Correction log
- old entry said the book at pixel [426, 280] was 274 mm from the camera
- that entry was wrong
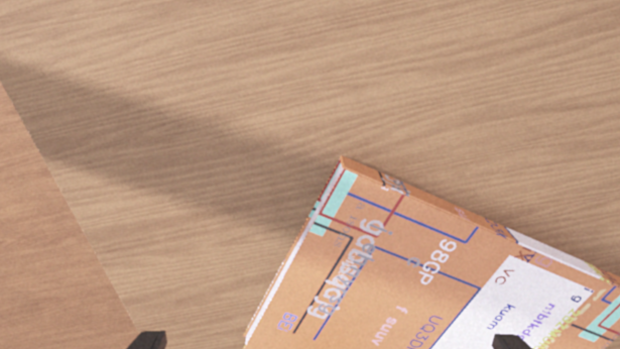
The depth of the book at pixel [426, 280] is 231 mm.
